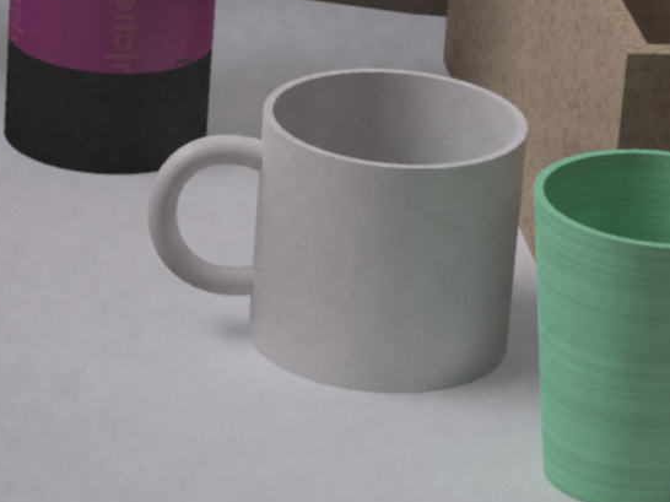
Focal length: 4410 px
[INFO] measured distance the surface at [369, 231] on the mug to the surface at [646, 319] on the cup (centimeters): 12
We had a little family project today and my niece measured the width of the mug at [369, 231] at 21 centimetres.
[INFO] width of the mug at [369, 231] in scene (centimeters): 21
